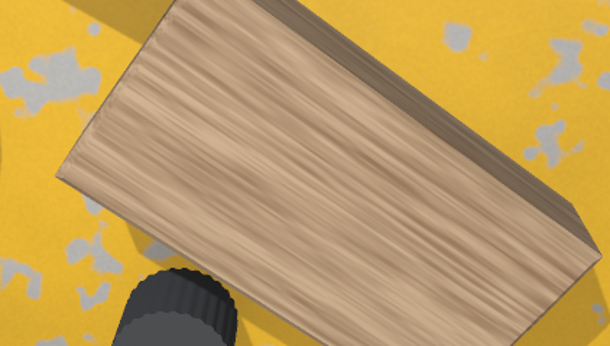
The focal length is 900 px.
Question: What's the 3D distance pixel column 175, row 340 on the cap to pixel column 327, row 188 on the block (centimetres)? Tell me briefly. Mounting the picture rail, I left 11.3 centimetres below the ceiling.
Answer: Roughly 4 cm.

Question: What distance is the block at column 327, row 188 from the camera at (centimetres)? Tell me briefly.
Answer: 13 cm or so.

